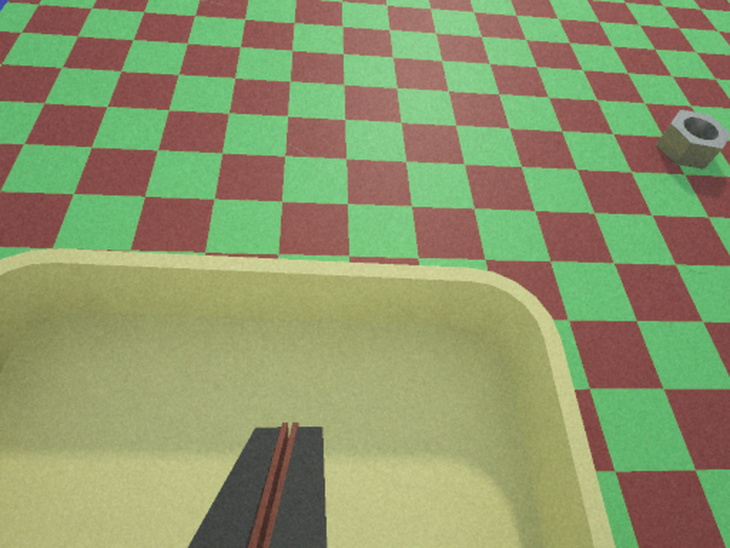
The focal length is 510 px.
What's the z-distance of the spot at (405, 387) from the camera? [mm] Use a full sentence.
Relative to the camera, the spot at (405, 387) sits at a depth of 168 mm.
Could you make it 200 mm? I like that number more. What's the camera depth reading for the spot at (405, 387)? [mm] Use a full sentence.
The camera is separated from the spot at (405, 387) by 168 mm.
